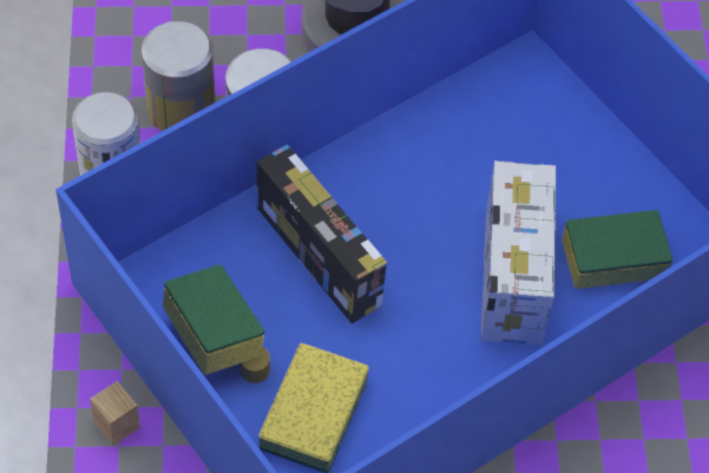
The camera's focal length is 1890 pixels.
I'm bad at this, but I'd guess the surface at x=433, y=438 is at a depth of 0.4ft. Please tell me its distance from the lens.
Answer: 5.5ft
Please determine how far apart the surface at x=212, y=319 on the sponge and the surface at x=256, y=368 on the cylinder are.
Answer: 0.2ft
